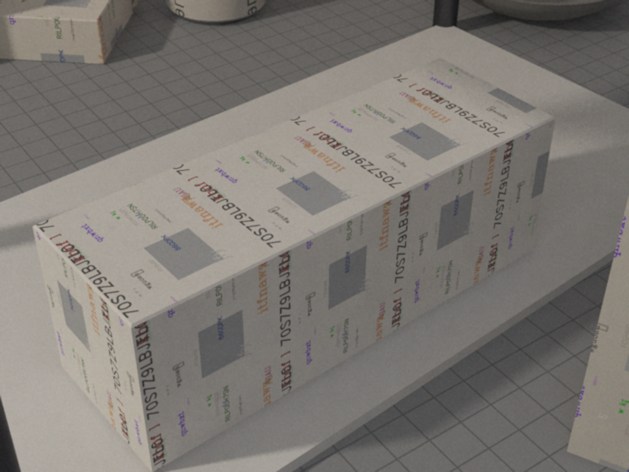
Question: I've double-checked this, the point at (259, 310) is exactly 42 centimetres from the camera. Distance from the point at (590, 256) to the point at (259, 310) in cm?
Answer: I get 21.6 centimetres.

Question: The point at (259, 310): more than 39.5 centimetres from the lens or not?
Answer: Yes.

